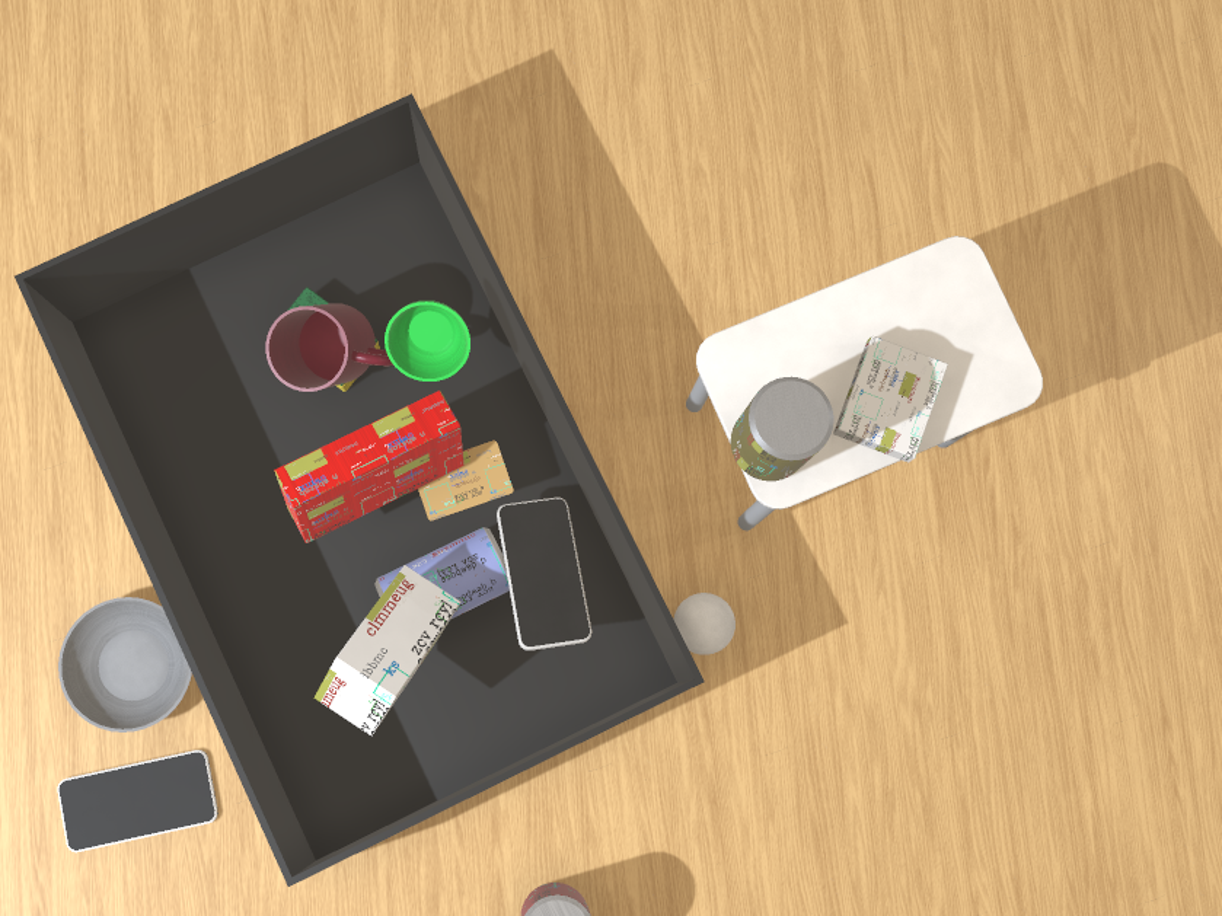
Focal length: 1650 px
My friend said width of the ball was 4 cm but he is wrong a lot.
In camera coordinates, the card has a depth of 158 cm.
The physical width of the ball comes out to 5 cm.
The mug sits 162 cm from the camera.
